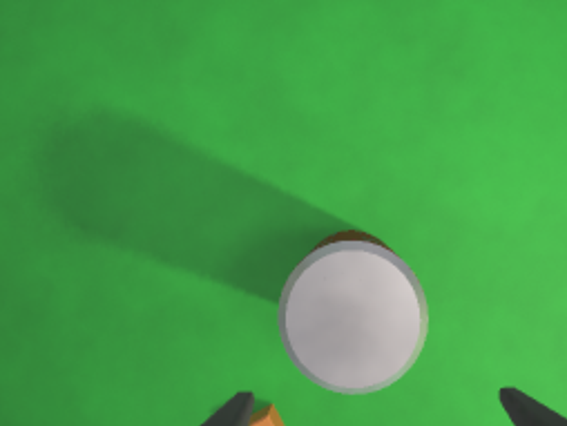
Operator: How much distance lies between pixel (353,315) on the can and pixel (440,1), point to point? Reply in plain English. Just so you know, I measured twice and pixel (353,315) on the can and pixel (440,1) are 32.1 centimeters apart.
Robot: The straight-line distance between pixel (353,315) on the can and pixel (440,1) is 32.1 centimeters.
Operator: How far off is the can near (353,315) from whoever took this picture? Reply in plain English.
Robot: The camera is separated from the can near (353,315) by 27.6 centimeters.
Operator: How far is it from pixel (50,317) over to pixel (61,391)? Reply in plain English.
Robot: Taking depth into account, pixel (50,317) and pixel (61,391) are 6.8 centimeters apart.
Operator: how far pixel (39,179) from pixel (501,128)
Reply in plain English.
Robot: Measured in 3D, the distance from pixel (39,179) to pixel (501,128) is 44.4 centimeters.
